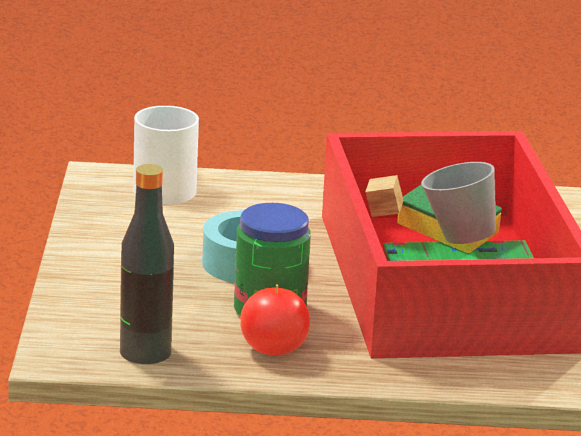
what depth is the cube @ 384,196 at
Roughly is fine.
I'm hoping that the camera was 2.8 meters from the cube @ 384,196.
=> It's roughly 2.6 meters from the lens.
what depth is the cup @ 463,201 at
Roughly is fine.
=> Estimated at 2.5 meters.
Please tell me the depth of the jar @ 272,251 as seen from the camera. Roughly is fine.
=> Approximately 2.5 meters.
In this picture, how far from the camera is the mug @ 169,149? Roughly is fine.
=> Depth: 2.8 meters.
